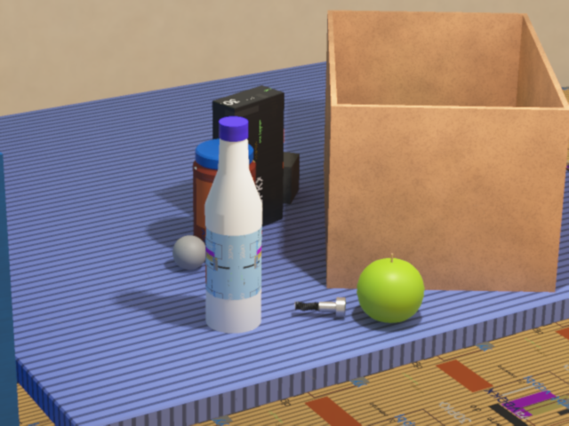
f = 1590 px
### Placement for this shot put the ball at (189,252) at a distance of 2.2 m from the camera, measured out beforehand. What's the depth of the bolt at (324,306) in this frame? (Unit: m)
2.09

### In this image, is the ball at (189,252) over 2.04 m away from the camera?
Yep

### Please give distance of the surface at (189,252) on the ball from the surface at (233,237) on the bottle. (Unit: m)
0.21

